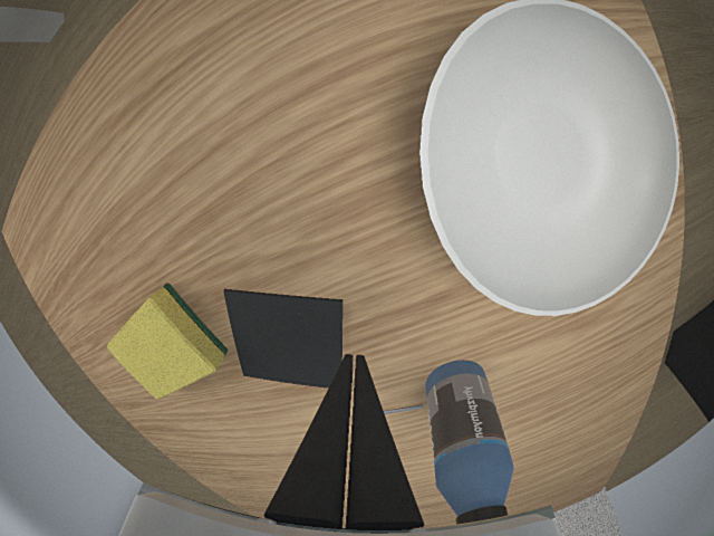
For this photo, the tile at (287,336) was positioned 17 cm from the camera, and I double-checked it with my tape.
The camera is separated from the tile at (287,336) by 17 cm.
